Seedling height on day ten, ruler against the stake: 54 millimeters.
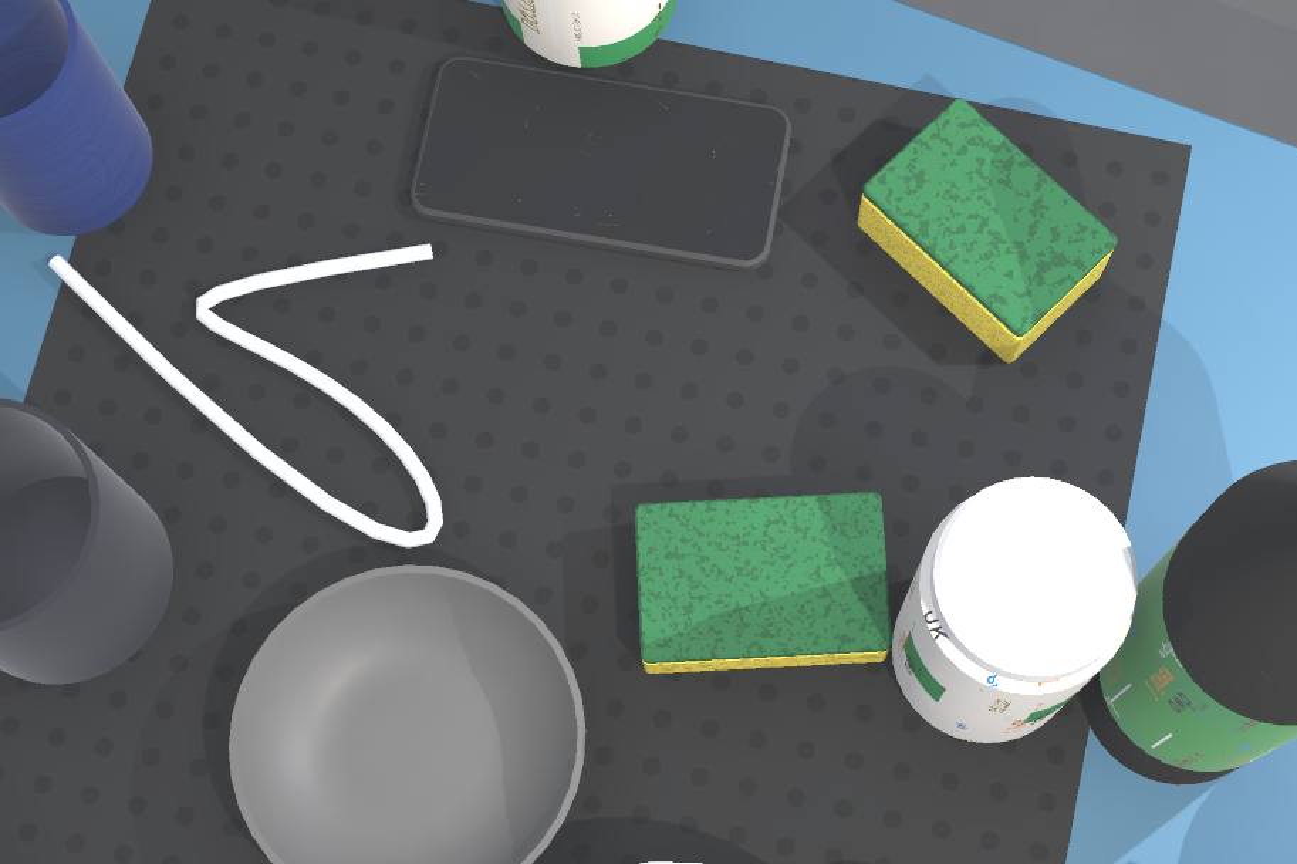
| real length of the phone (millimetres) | 149 |
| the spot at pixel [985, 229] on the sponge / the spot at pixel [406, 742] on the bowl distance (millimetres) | 301 |
